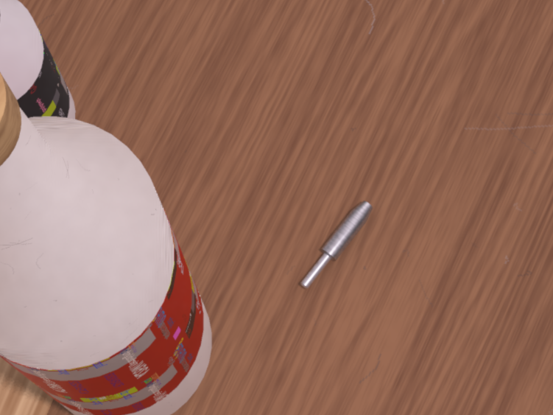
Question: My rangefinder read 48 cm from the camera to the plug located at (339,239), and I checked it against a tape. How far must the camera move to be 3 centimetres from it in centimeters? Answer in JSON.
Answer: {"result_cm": 45}

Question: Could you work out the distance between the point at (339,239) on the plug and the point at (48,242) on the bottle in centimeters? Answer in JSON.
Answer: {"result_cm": 18.7}

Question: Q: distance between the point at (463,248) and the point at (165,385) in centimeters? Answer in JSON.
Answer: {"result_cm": 11.9}

